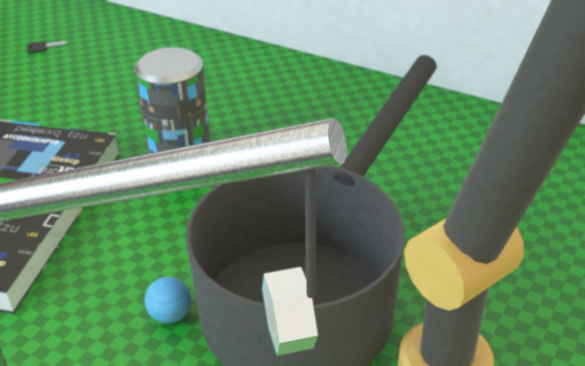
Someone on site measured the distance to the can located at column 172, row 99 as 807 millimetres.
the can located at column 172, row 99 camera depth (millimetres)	807
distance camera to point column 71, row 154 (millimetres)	869
